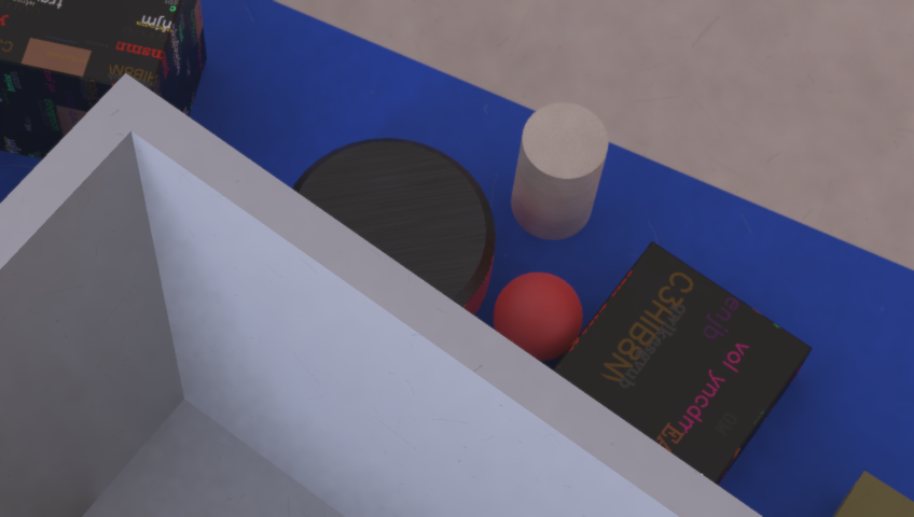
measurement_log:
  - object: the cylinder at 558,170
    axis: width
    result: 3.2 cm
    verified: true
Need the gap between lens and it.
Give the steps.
Real size = 3.2 cm, as given
Opposite edges: (518, 164), (599, 178)
Size in pixels = √((599 - 518)² + (178 - 164)²) = 82 px
Focal length ≈ 1960 px
Depth = focal length × real size / size in pixels = 1960 × 3.2 / 82 = 76.5 cm
